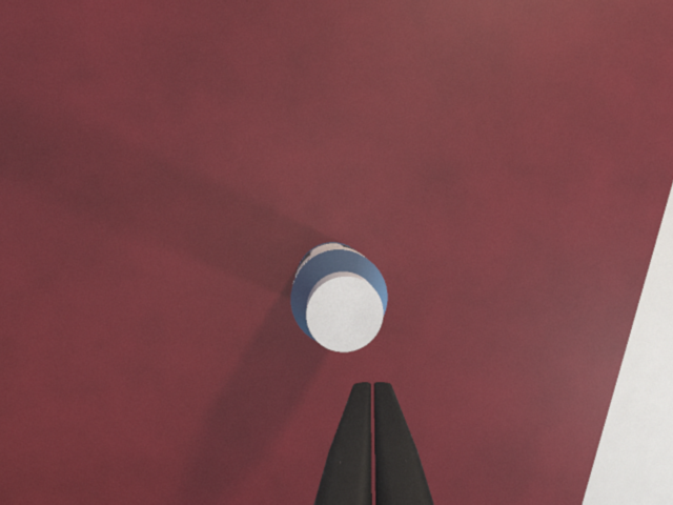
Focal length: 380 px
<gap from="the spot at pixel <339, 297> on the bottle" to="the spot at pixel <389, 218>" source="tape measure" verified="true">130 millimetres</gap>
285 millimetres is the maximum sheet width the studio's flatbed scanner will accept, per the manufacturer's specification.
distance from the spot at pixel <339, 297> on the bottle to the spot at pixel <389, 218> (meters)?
0.13 m.
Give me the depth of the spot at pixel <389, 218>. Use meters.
0.293 m.
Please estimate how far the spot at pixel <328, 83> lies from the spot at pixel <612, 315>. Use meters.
0.312 m.
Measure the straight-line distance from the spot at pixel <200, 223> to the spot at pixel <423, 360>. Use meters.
0.204 m.
